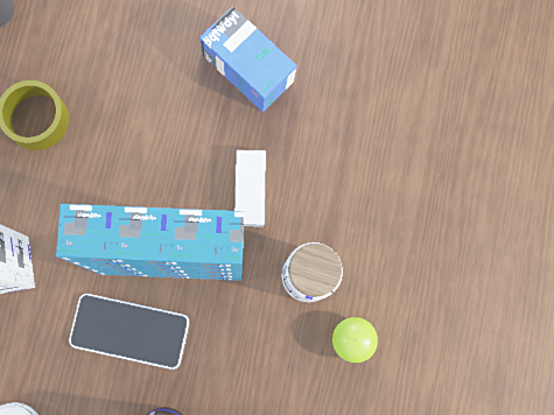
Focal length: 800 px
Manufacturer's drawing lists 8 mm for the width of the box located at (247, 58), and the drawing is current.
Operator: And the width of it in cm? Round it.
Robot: 8 mm can't be right. It looks like about 8 cm.
